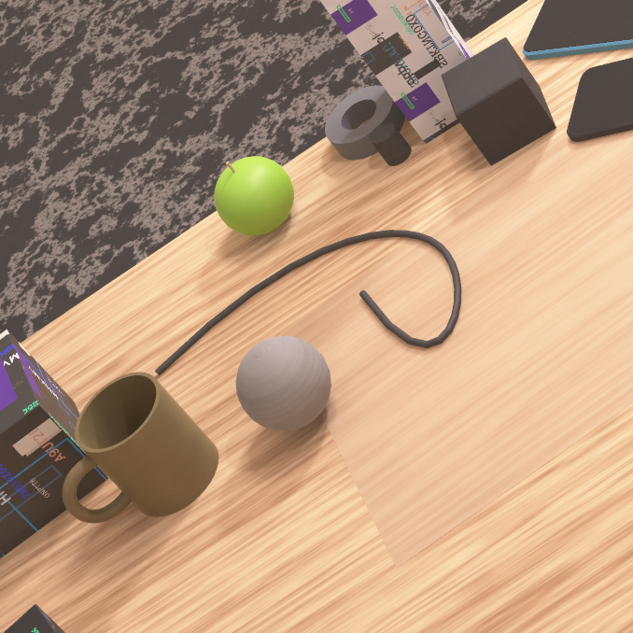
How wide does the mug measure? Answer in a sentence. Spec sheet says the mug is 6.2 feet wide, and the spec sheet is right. Roughly 0.4 feet. The 6.2 feet figure must have the wrong number or unit.
